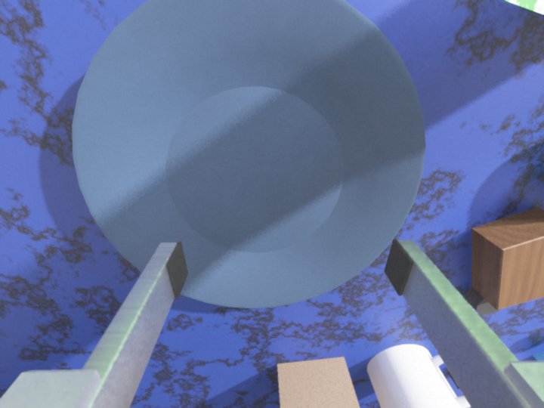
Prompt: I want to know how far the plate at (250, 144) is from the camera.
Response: 186 mm.

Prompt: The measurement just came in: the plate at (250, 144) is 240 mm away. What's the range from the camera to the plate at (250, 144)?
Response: 240 mm.

